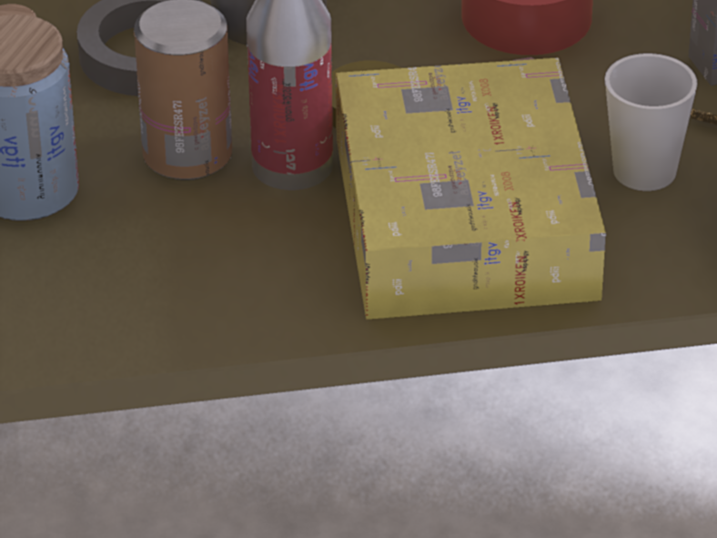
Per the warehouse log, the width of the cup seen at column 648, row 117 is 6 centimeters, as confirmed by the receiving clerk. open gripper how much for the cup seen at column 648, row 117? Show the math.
Real size: about 6.0 cm (your figure)
No estimate is needed, so the answer is 6.0 cm.
